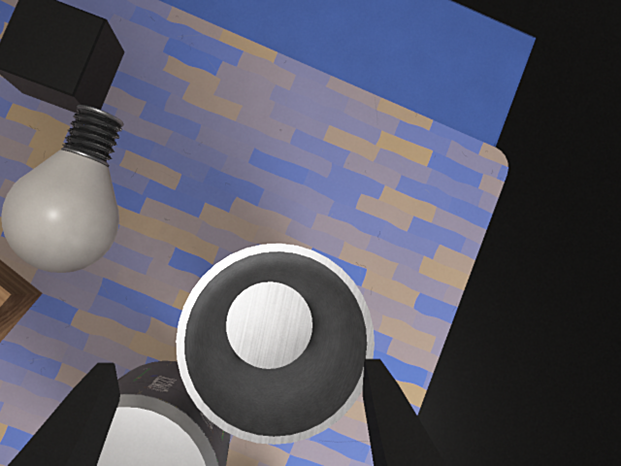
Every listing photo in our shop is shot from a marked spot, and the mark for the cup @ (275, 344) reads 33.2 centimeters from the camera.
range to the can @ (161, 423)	22.1 centimeters
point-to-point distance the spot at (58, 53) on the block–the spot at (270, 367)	20.1 centimeters
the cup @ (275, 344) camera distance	33.2 centimeters
